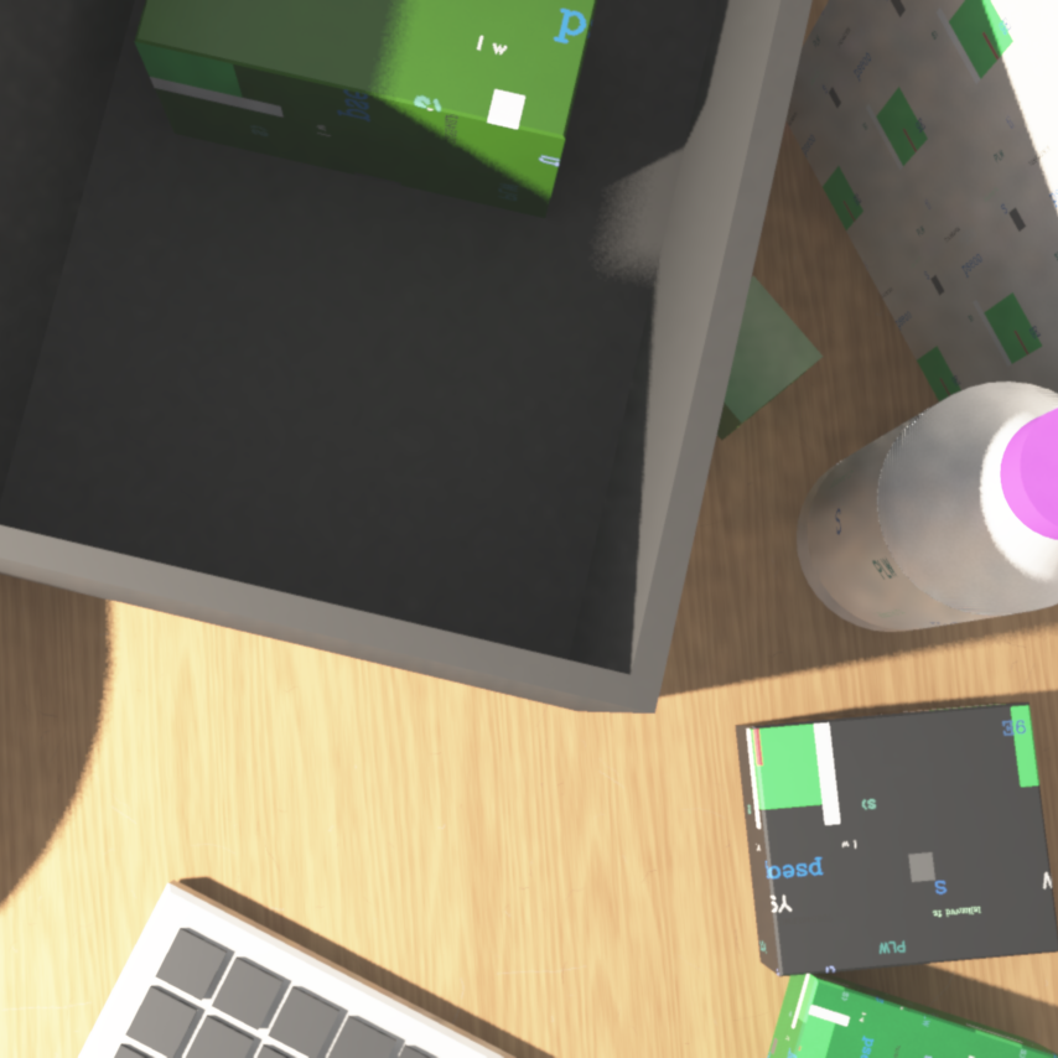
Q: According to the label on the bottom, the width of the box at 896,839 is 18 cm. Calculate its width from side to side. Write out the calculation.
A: Physical span = 18.0 cm (as stated)
No estimate is needed, so the answer is 18.0 cm.
